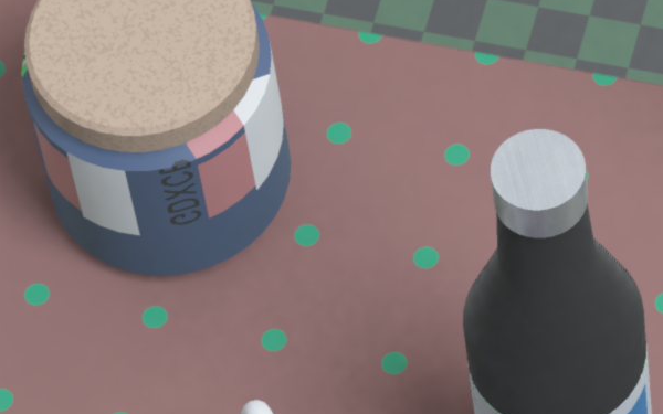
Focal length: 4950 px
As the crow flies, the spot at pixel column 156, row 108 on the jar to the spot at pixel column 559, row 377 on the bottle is 0.2 metres.
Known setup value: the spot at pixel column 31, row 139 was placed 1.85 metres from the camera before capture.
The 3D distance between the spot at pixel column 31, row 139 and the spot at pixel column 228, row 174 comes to 0.11 metres.
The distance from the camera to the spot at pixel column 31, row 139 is 1.85 metres.
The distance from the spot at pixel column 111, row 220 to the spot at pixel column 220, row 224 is 0.04 metres.
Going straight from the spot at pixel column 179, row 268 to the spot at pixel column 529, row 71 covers 0.15 metres.
